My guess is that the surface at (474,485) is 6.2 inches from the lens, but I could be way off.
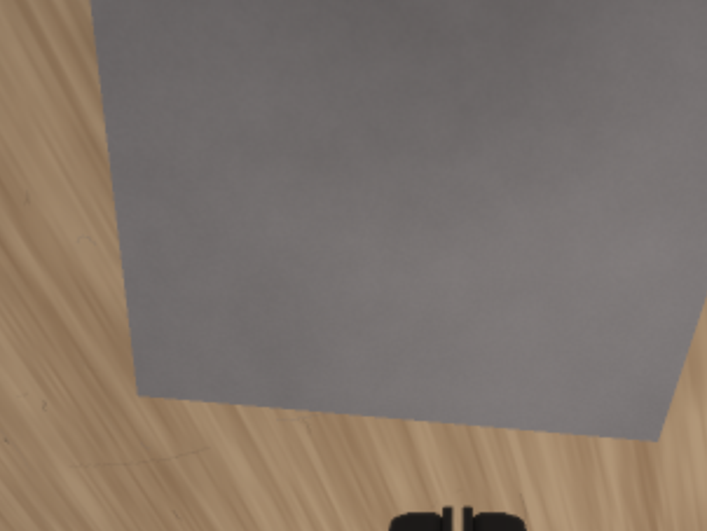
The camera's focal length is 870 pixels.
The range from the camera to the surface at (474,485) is 7.4 inches.
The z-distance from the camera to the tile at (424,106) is 5.5 inches.
